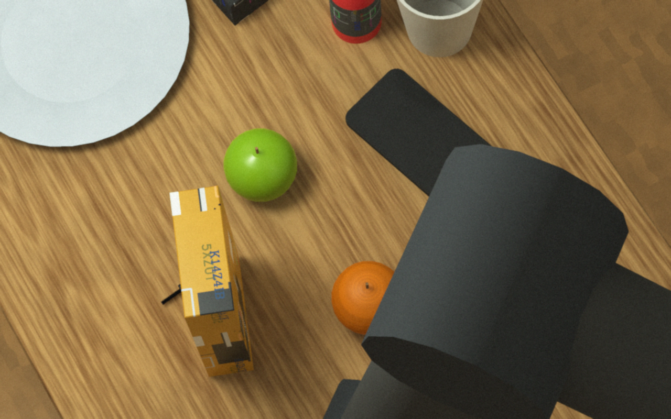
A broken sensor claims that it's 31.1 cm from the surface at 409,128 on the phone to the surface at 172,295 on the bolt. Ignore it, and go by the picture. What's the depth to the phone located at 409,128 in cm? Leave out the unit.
172.3

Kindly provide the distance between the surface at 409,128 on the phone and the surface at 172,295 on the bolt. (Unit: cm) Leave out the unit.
25.5

